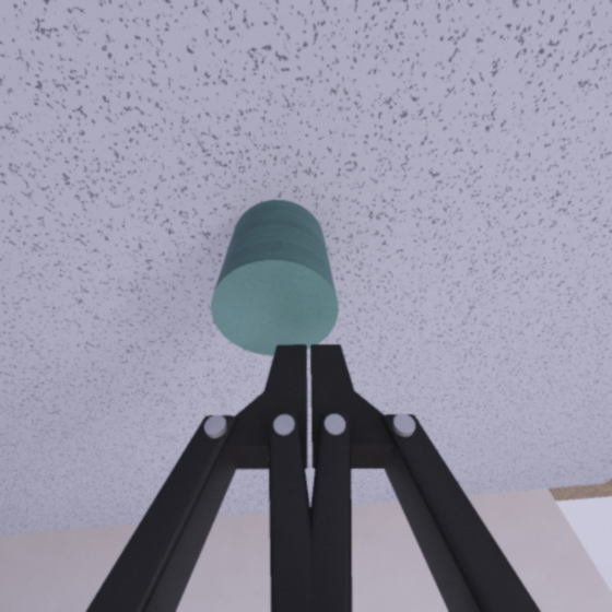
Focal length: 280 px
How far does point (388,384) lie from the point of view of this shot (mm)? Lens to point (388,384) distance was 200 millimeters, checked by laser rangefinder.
200 millimeters
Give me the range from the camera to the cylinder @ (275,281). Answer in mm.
83 millimeters
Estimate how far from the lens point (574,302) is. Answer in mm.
158 millimeters
